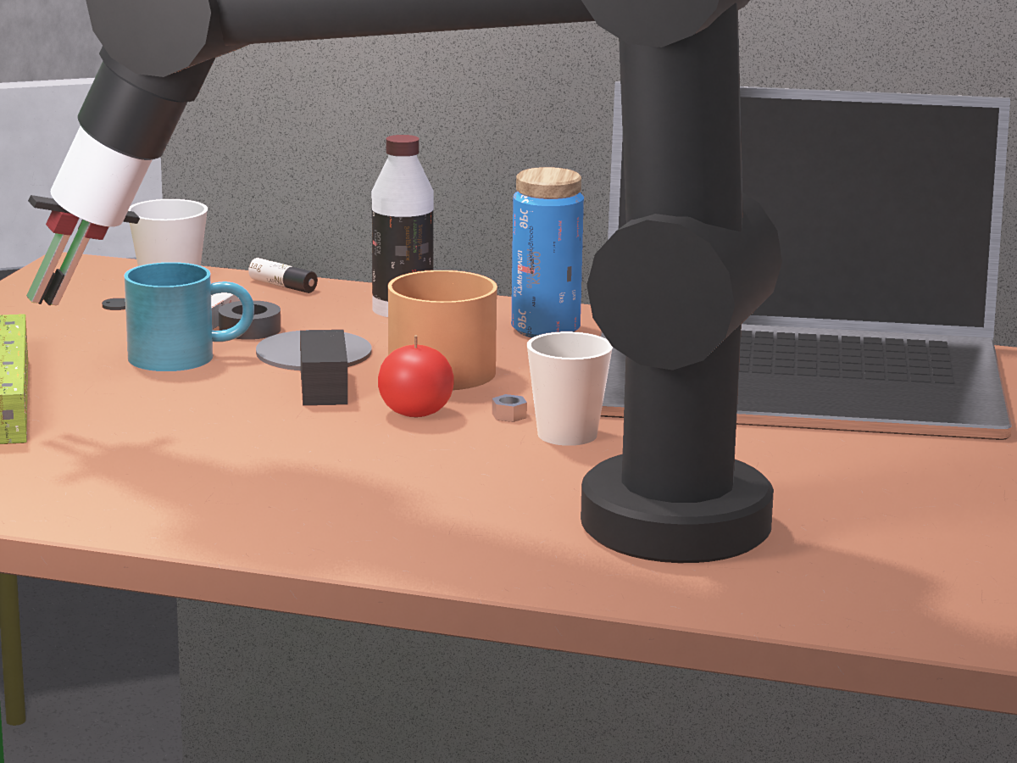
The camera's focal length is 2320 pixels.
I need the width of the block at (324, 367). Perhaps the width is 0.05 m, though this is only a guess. Roughly 0.04 m.
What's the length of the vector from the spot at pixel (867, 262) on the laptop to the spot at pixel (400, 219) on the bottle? ~0.42 m
